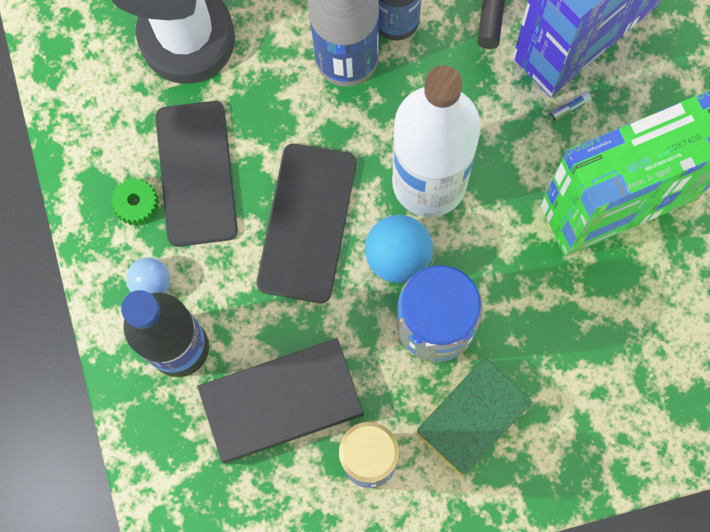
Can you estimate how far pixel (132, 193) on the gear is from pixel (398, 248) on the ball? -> Roughly 27.7 cm.
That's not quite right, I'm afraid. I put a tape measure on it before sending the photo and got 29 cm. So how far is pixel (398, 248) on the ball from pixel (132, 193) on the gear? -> It's 29 cm.
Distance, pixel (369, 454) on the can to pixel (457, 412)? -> It comes to 14.8 cm.
